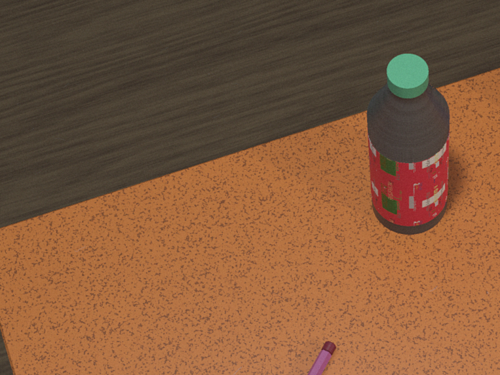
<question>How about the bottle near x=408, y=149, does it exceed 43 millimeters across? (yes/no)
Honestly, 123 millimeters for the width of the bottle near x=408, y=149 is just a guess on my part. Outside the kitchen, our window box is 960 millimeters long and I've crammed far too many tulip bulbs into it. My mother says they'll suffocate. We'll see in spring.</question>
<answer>Yes.</answer>
